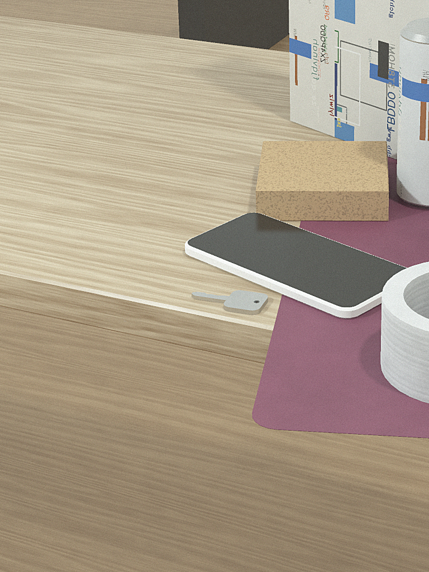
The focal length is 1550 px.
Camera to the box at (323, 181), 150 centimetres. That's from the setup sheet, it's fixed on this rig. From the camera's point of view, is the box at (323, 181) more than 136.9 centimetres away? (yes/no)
Yes.
